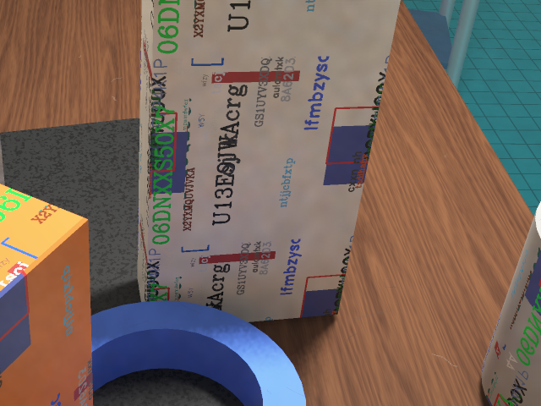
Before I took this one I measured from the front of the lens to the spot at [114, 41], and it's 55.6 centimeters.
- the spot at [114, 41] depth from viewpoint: 55.6 centimeters.
